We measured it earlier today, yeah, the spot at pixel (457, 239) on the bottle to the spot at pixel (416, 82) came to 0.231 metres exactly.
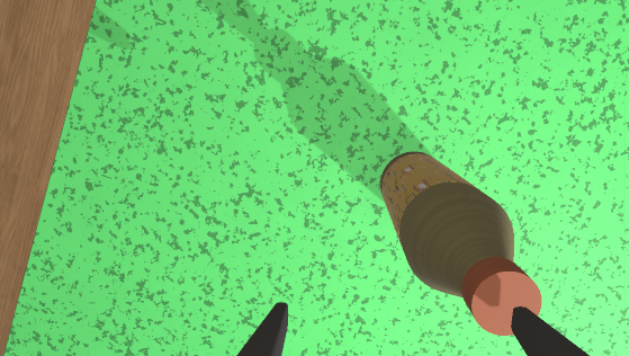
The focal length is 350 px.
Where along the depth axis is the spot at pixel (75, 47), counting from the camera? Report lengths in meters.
1.296 metres
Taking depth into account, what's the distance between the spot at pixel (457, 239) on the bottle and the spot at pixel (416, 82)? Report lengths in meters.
0.231 metres
